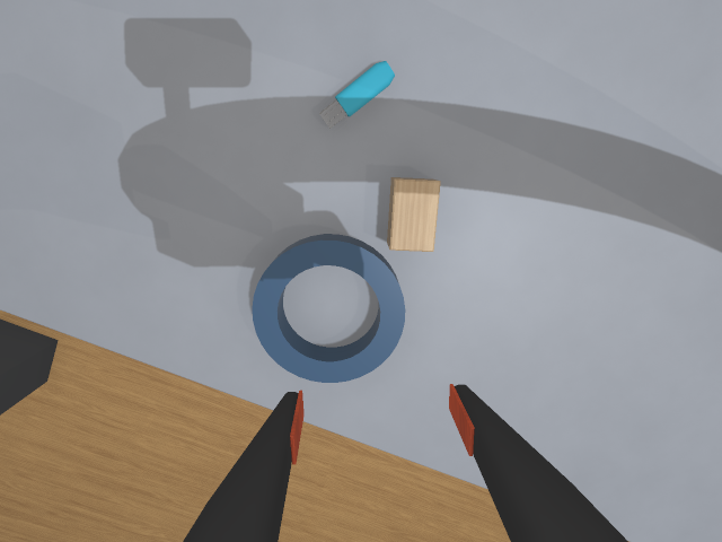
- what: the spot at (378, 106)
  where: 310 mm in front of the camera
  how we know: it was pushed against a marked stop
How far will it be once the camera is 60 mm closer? That would be 250 mm.
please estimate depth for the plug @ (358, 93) 295 mm.
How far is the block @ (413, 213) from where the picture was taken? The camera is 301 mm from the block @ (413, 213).
